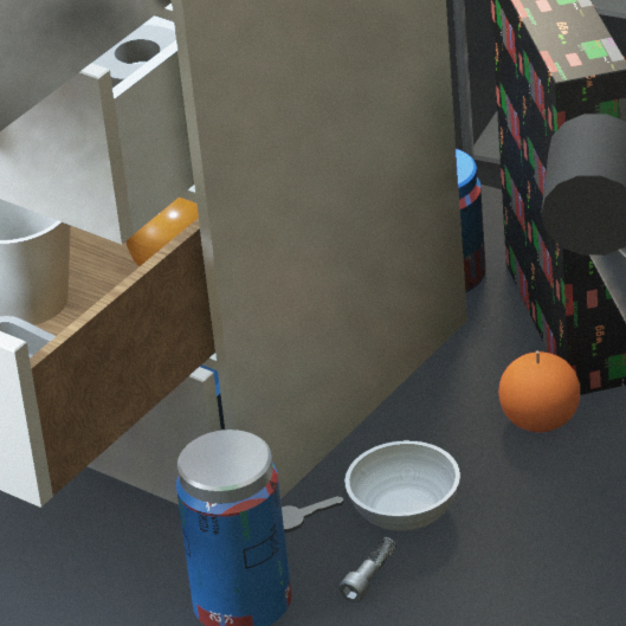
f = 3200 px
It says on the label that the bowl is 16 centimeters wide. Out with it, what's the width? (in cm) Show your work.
True size ≈ 16.0 cm (your figure)
So the width is 16.0 cm.
